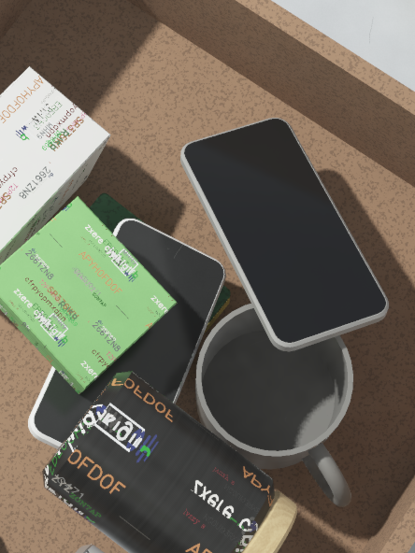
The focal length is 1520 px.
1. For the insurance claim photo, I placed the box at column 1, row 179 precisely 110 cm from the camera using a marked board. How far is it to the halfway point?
55 cm.
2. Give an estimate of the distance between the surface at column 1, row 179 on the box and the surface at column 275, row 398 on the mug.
27.5 cm.
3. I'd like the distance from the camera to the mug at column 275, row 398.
118.4 cm.
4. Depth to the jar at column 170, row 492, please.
98.1 cm.
